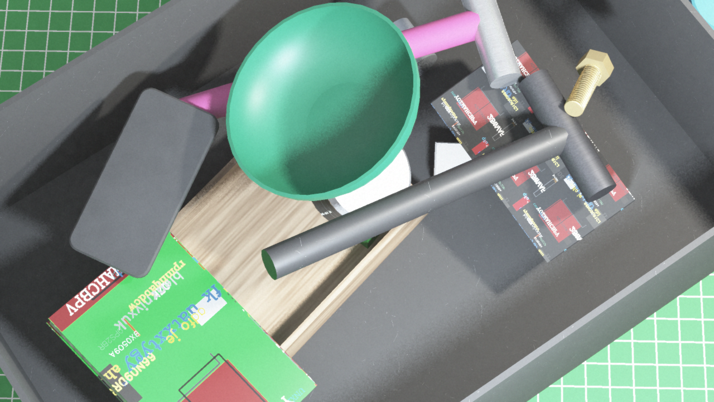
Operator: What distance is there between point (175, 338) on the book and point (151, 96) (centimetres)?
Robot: 20
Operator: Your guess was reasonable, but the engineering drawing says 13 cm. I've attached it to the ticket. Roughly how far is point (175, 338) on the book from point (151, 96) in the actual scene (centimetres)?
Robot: 13
